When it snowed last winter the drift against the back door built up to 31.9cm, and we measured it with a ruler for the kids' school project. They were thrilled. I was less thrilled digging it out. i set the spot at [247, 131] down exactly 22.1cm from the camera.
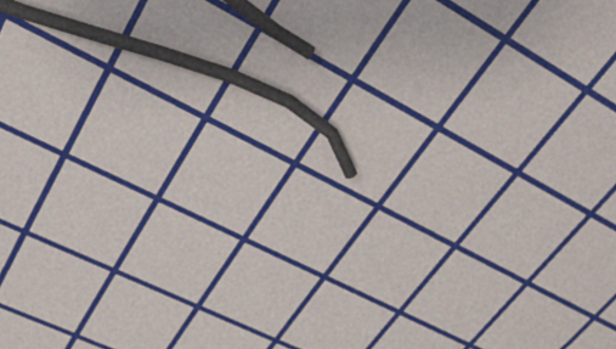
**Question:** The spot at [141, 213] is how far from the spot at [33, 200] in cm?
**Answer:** 3.9

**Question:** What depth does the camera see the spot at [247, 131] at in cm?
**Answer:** 22.1

